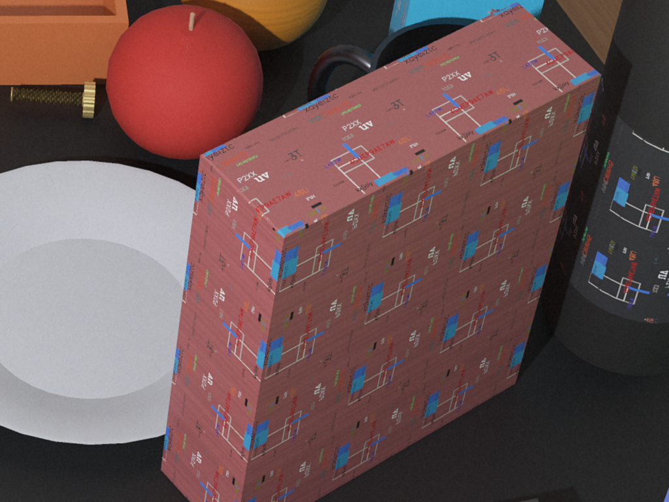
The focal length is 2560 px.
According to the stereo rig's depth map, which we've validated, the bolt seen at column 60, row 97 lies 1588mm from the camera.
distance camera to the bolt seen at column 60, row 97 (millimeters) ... 1588
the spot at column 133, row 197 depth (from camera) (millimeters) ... 1534
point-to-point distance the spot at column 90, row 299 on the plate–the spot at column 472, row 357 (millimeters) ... 230
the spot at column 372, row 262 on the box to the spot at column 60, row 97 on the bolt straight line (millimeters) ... 375
